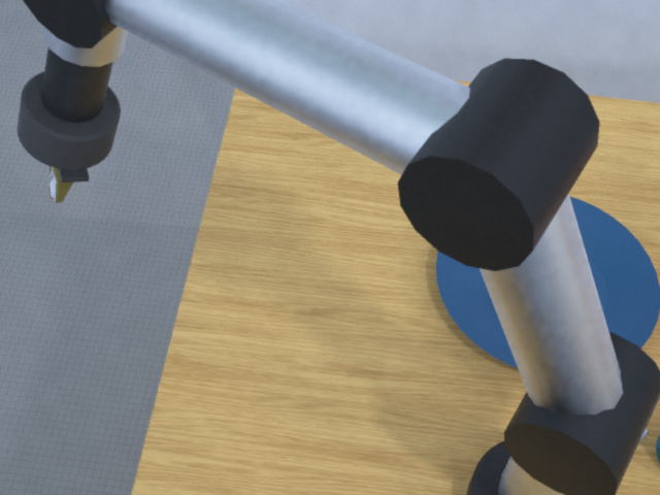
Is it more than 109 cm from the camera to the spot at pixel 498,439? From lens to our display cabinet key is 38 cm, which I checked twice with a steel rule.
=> no
